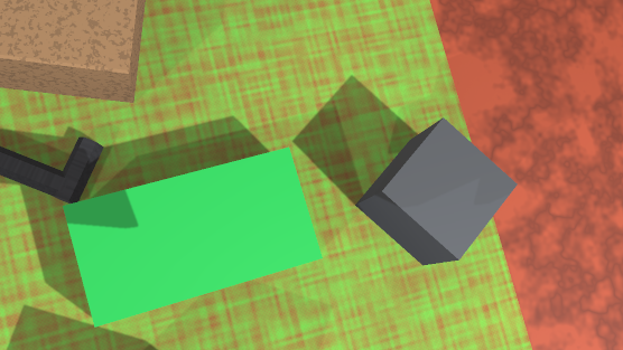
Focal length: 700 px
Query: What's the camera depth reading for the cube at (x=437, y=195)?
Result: About 9 inches from the camera.
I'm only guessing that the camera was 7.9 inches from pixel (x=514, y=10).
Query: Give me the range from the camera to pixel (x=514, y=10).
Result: Roughly 11.3 inches from the viewpoint.
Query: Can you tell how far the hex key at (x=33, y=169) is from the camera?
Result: Around 9.1 inches.
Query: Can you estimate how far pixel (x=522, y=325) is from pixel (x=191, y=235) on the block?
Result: 5.1 inches
